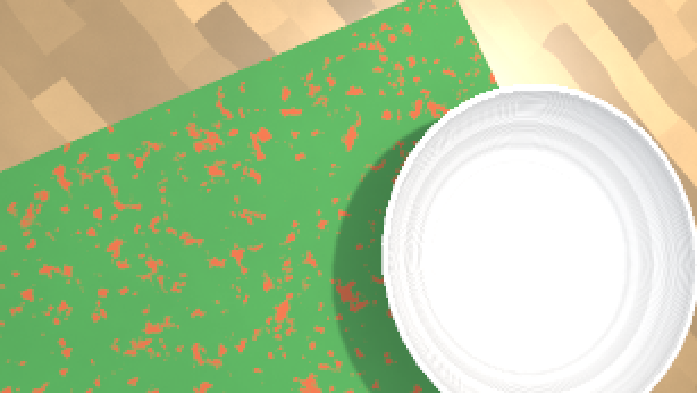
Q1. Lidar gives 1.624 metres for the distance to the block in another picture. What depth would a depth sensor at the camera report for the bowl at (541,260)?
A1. 0.467 metres

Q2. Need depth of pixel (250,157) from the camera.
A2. 0.436 metres

